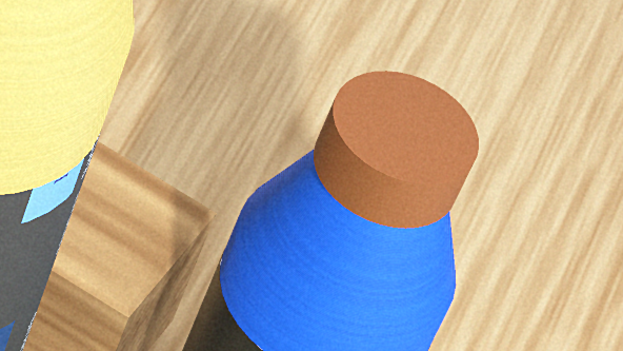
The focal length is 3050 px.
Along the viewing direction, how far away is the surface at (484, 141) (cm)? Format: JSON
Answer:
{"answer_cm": 79.1}
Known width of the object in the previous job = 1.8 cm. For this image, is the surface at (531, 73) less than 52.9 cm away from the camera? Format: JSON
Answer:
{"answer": false}
